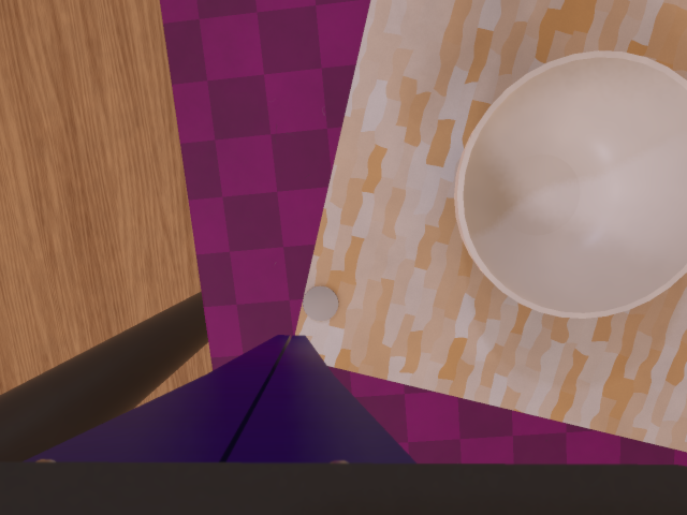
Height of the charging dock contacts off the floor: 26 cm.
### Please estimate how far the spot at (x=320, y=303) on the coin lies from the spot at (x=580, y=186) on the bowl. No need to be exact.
Straight line: 19 cm.

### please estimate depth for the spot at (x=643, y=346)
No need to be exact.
Looks like 25 cm.

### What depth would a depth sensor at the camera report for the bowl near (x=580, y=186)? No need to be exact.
About 23 cm from the camera.

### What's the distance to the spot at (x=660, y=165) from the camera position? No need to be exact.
Looks like 20 cm.

